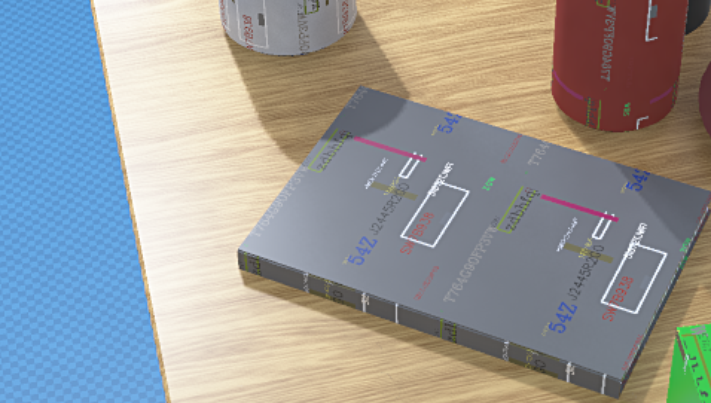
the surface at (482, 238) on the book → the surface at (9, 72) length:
57.8 in
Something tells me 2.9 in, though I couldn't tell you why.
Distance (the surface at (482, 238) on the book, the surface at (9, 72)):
57.8 in
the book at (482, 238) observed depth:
38.9 in
